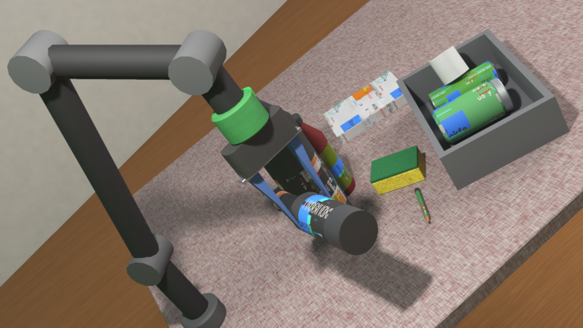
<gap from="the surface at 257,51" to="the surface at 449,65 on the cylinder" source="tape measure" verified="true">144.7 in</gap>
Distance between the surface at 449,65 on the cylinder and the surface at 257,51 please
144.7 in.
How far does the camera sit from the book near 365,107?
69.5 in.
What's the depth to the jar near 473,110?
56.9 in.
